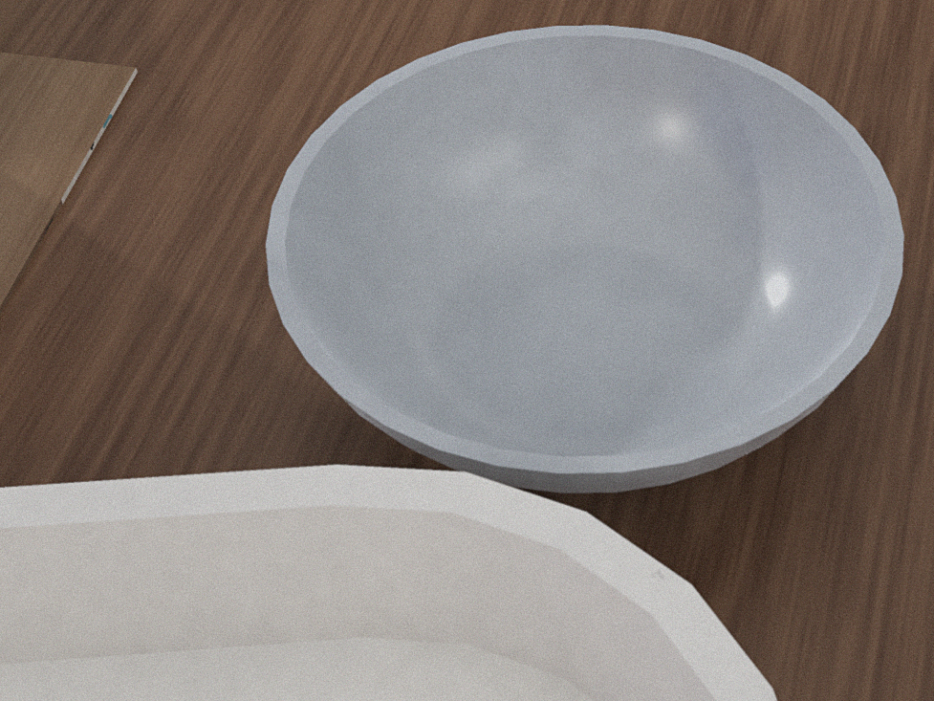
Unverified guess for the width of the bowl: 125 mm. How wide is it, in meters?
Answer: 0.1
